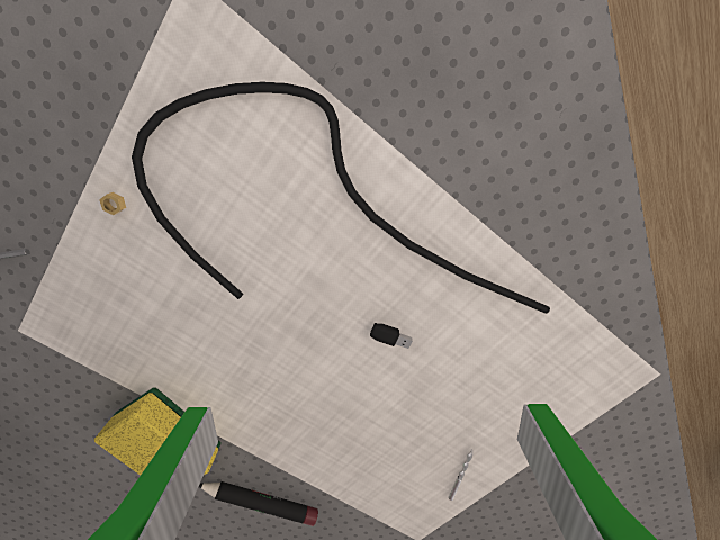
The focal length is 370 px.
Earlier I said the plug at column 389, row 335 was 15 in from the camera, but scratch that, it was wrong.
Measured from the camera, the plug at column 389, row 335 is 11.4 in away.
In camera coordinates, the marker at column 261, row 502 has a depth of 14.6 in.
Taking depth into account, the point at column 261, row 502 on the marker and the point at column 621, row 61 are 51 in apart.
